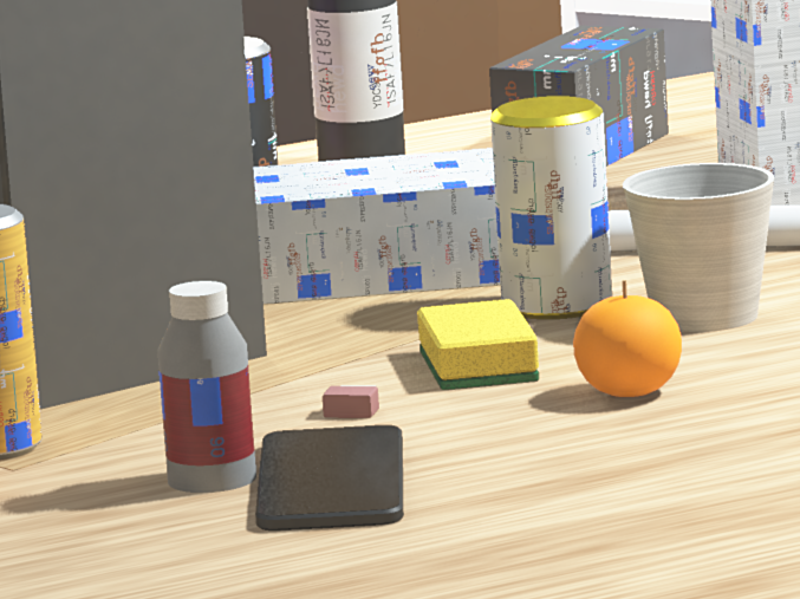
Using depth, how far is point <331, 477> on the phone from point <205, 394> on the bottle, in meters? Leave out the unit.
0.08
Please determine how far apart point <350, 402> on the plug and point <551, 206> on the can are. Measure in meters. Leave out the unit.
0.22
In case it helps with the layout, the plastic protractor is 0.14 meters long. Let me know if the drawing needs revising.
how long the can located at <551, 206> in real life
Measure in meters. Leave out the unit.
0.13
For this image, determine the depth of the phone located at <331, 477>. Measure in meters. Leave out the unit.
2.39
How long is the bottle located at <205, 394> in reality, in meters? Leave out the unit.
0.11
